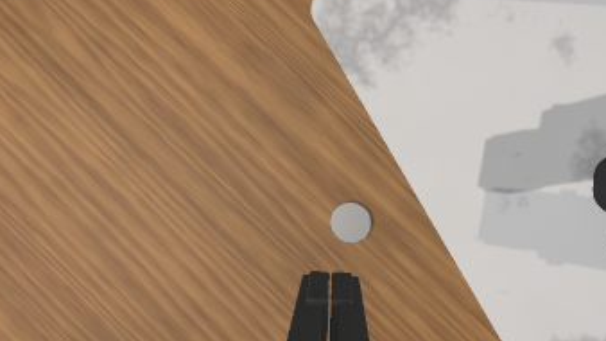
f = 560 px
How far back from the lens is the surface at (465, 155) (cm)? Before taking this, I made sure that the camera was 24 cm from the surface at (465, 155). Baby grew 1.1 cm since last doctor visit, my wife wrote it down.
24
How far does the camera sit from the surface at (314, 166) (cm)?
25.6
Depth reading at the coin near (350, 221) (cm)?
25.5
